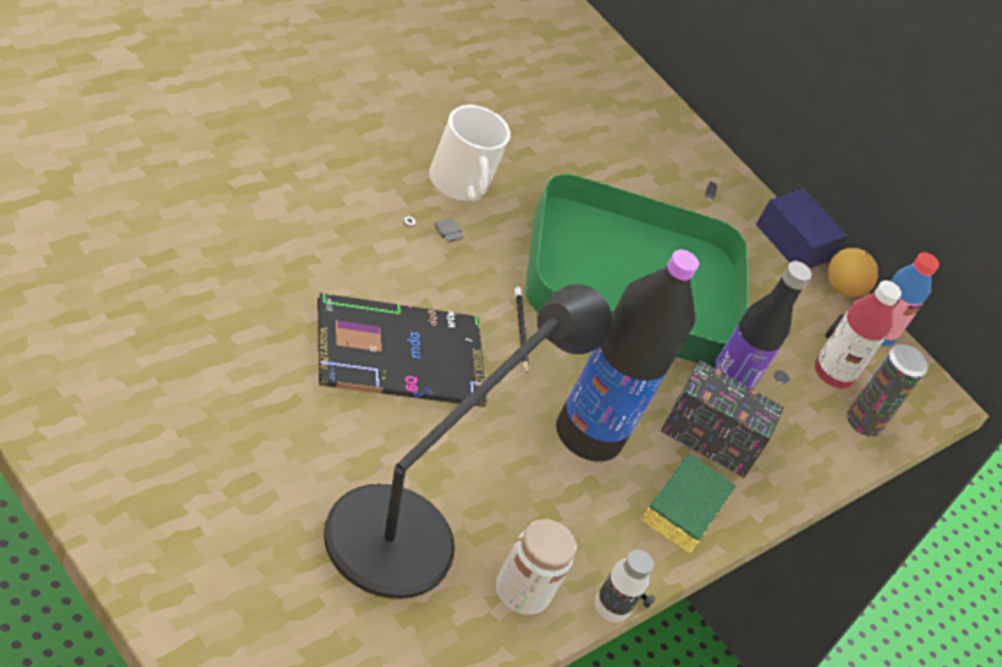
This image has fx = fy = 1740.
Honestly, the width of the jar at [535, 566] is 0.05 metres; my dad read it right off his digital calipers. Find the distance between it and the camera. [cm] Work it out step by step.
Physical size ≈ 5.0 cm (your figure)
Endpoints: (510, 552), (561, 581)
Apparent size = sqrt((561 - 510)^2 + (581 - 552)^2) = 59 px
Distance = focal length * physical size / apparent size = 1740 * 5.0 / 59 = 147.5 cm
